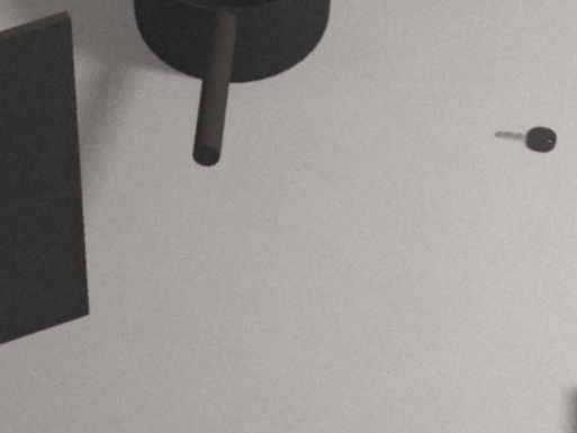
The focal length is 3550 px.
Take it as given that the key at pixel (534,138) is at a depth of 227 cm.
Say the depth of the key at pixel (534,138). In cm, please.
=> 227 cm
